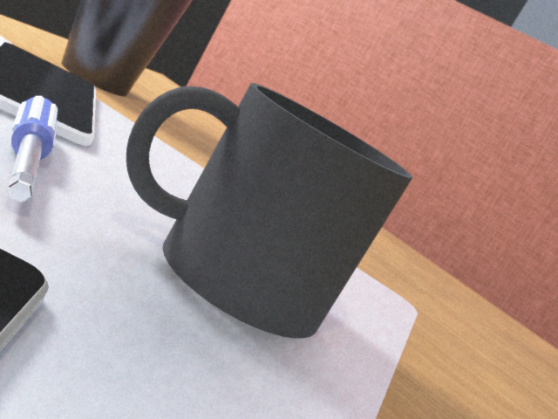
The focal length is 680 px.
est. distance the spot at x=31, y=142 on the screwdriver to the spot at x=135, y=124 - 0.051 metres
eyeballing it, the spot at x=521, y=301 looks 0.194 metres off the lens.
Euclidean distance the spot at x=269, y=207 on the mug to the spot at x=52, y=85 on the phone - 0.235 metres
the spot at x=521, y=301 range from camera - 0.658 metres
